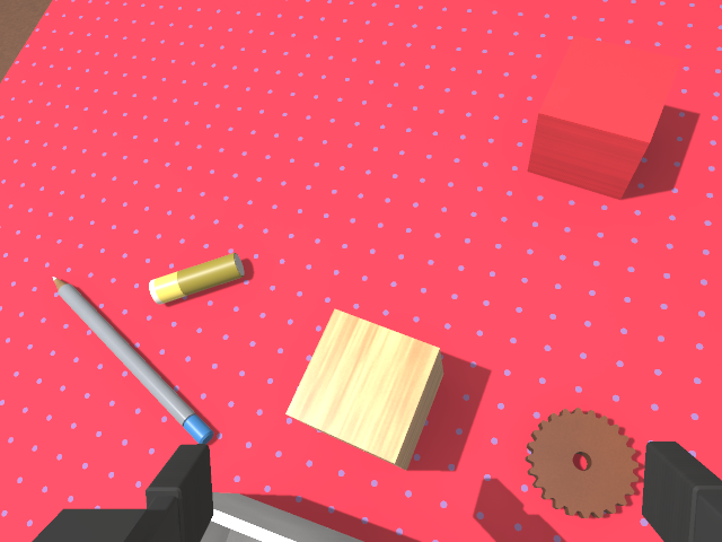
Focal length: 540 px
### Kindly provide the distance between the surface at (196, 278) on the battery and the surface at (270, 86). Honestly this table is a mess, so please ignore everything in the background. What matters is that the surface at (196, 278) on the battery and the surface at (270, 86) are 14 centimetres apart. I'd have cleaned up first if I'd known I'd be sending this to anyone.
14 centimetres

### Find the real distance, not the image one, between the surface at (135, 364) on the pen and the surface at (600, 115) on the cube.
25.5 centimetres

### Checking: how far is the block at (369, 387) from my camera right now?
21.5 centimetres

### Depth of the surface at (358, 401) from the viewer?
21.4 centimetres

